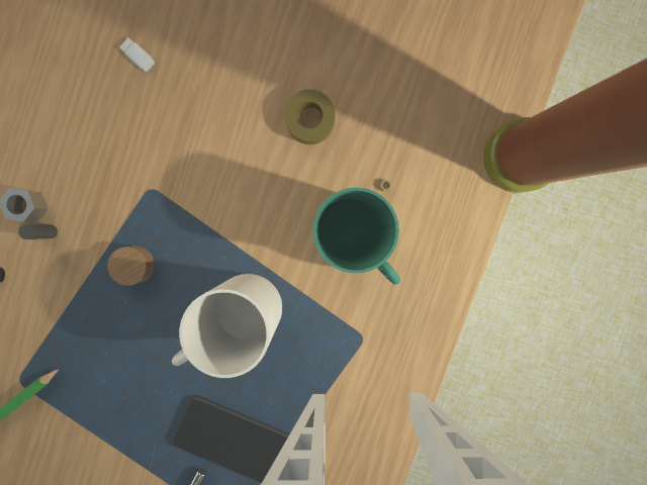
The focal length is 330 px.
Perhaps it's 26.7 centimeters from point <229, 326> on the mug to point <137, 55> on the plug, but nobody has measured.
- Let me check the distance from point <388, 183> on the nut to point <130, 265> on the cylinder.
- 33.5 centimeters
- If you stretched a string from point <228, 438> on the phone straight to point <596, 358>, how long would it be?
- 121 centimeters
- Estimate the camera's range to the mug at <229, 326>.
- 42.7 centimeters
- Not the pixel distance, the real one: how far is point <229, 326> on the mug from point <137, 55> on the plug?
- 35.7 centimeters
